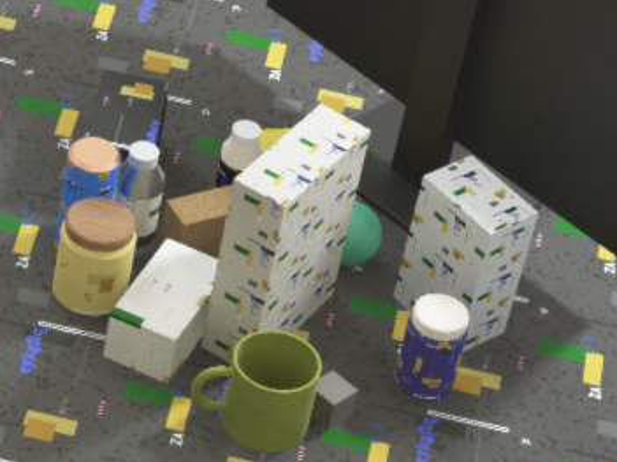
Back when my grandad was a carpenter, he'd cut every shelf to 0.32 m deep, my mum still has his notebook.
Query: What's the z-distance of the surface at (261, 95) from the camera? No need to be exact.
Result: 3.2 m
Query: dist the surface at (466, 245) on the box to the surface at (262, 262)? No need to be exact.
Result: 0.2 m
